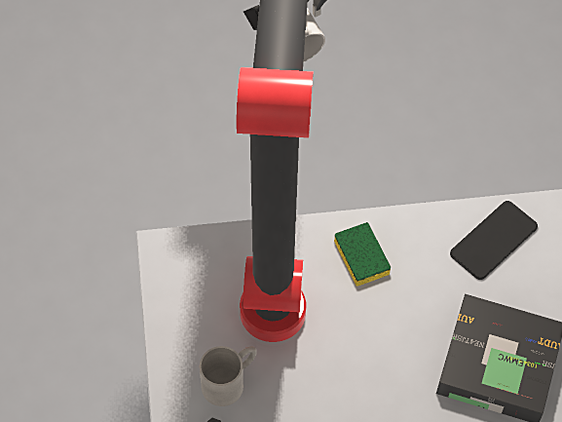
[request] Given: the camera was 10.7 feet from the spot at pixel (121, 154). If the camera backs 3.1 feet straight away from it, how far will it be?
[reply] 13.8 feet
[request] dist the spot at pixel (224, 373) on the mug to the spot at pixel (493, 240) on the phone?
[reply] 1.7 feet
